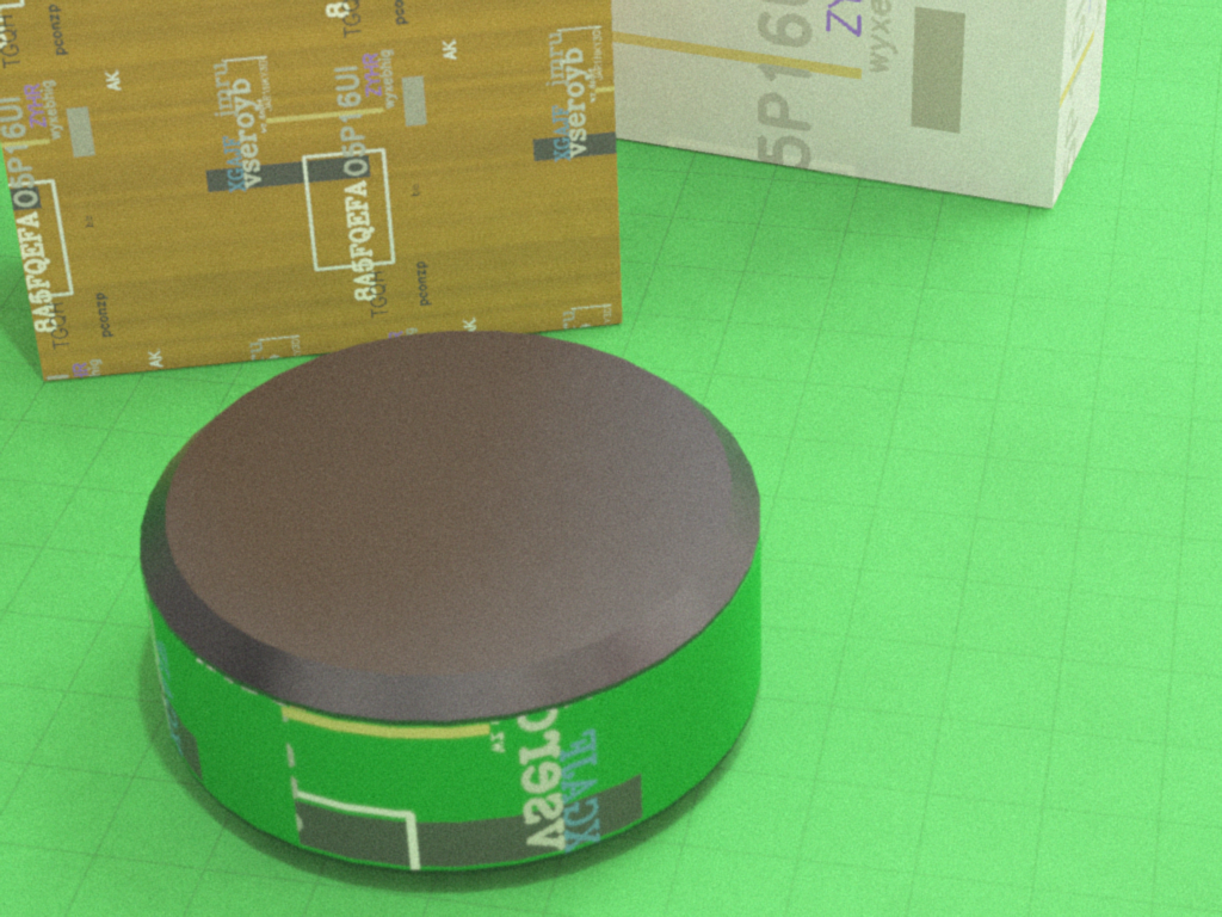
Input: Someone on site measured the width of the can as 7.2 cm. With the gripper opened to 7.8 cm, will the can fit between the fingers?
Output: yep
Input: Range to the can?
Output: 32.8 cm
